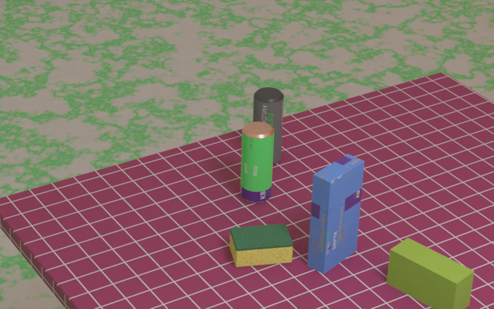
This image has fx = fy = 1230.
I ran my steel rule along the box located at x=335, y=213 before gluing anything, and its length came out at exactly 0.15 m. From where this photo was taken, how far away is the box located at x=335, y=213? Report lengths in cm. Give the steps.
Real span ≈ 15.0 cm (from the question)
Edges: (329, 269), (339, 158)
Span in the image = √((339 − 329)² + (269 − 158)²) = 111 px
Depth = focal length × real span ÷ span in the image = 1230 × 15.0 ÷ 111 = 166.2 cm
